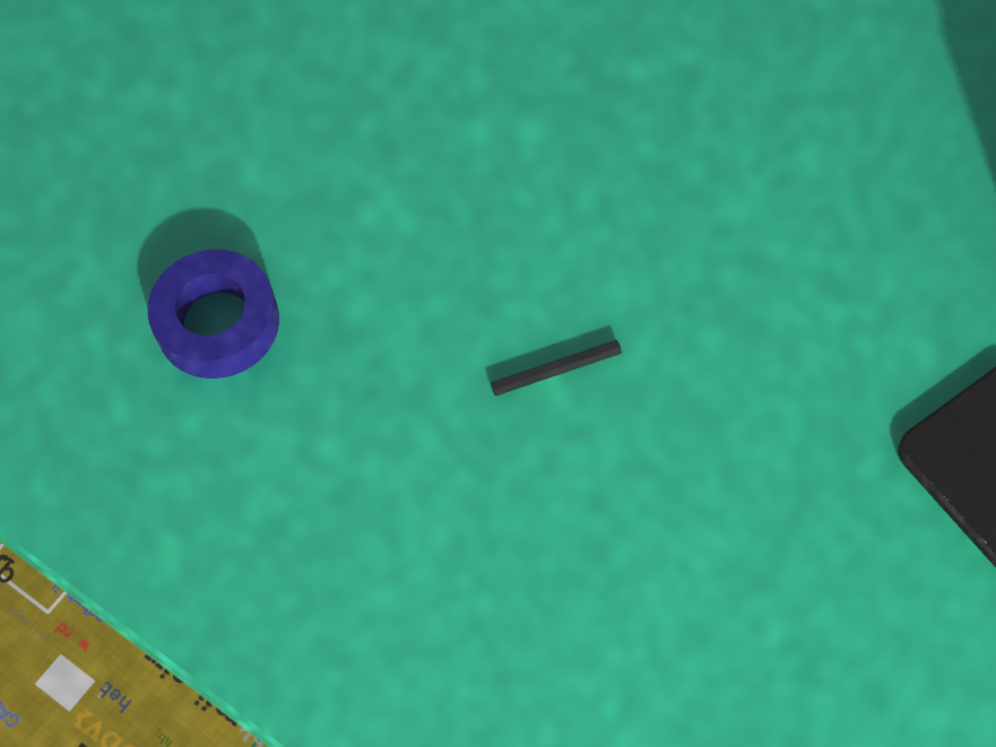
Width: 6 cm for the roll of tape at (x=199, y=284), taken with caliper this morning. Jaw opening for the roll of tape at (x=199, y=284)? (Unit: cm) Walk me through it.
Physical size = 6.0 cm (from the question)
So the width is 6.0 cm.
